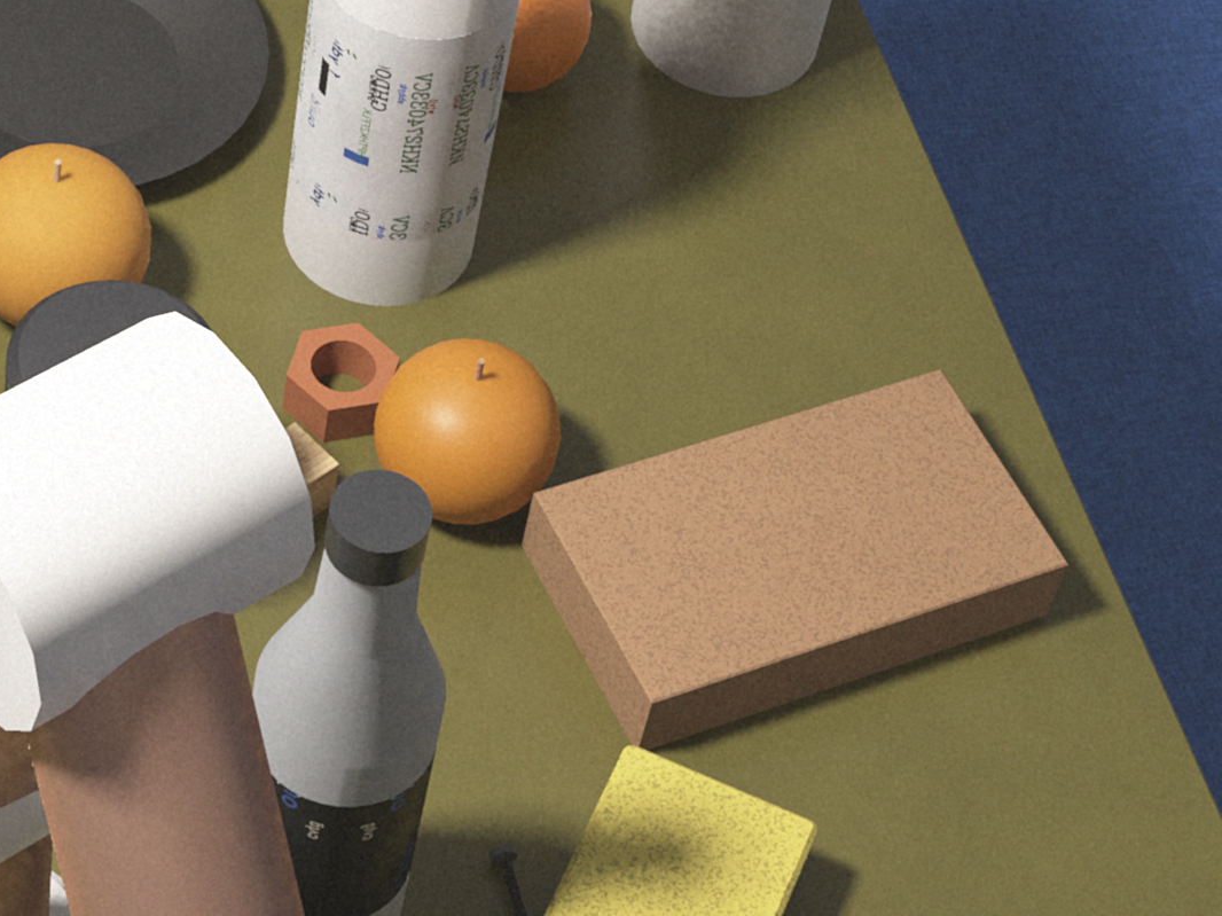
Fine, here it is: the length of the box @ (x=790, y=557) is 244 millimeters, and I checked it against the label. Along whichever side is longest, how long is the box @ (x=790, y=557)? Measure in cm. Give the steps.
Real size = 24.4 cm (your figure)
There's nothing to calculate: the length is 24.4 cm.
